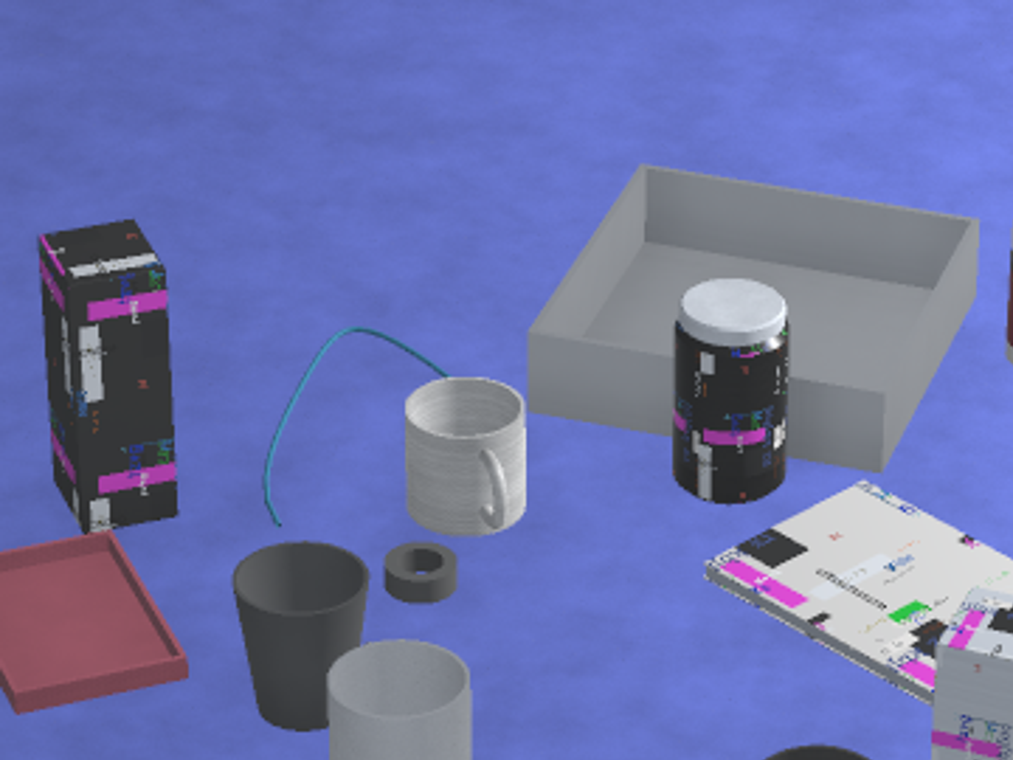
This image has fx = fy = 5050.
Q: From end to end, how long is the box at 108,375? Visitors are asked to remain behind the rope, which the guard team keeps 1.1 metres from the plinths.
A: 0.22 metres
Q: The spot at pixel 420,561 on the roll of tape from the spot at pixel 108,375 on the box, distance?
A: 0.25 metres
